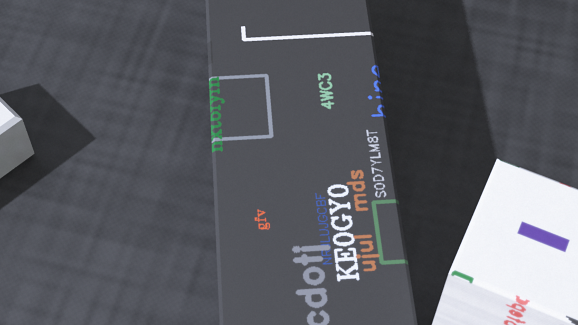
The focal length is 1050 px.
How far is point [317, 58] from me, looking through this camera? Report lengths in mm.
259 mm.
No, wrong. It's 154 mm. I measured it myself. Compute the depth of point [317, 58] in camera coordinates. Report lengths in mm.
154 mm.
